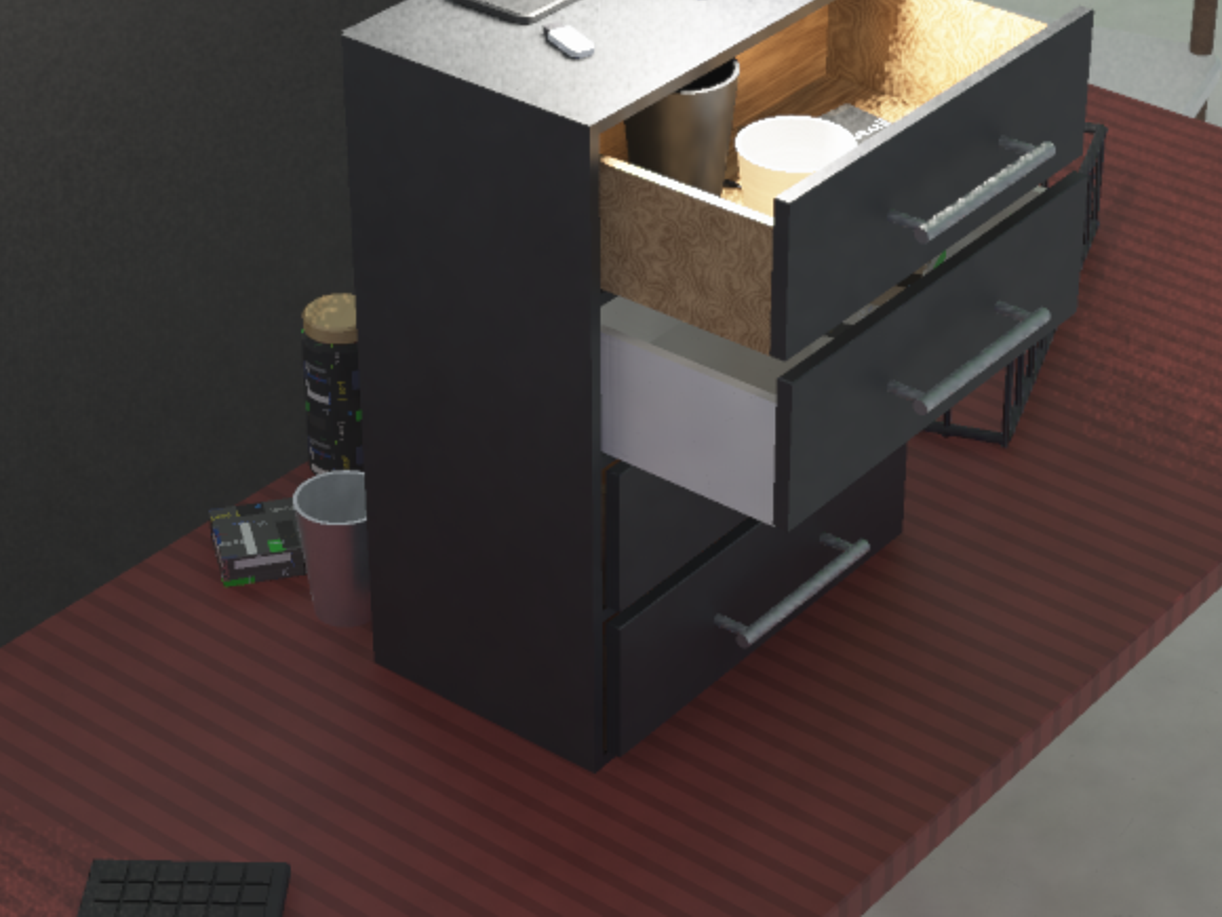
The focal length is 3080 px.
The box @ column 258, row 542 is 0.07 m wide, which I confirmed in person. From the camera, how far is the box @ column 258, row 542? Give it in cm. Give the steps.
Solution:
Real size ≈ 7.0 cm (your figure)
Edges: (215, 548), (298, 536)
Size in pixels = sqrt((298 - 215)^2 + (548 - 536)^2) = 84 px
Distance from the camera = focal length * real size / size in pixels = 3080 * 7.0 / 84 = 256.7 cm
